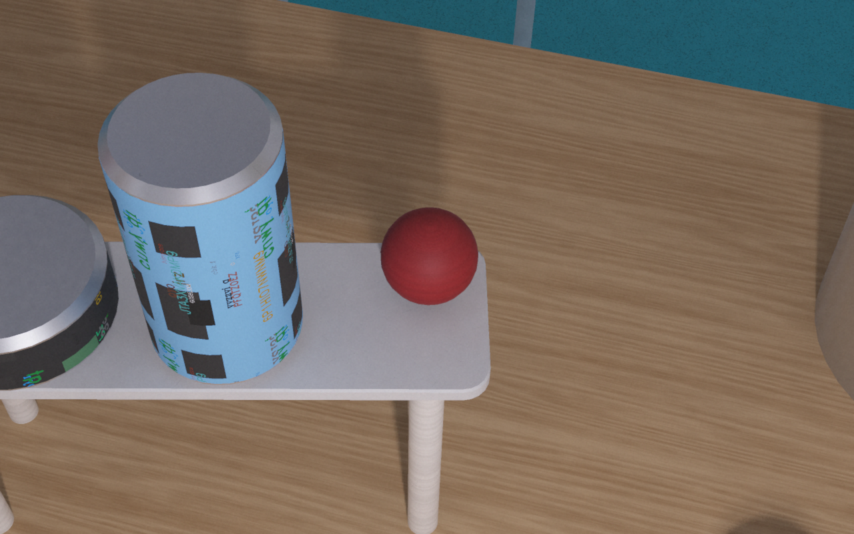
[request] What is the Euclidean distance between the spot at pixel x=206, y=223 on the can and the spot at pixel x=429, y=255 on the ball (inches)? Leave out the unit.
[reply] 4.5
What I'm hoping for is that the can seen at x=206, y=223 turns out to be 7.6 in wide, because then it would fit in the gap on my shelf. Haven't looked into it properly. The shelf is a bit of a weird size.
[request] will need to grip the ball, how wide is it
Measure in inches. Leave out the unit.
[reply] 1.6
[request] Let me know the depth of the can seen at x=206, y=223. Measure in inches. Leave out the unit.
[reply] 16.5
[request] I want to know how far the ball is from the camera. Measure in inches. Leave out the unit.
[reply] 19.7
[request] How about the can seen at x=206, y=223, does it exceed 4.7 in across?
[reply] No.
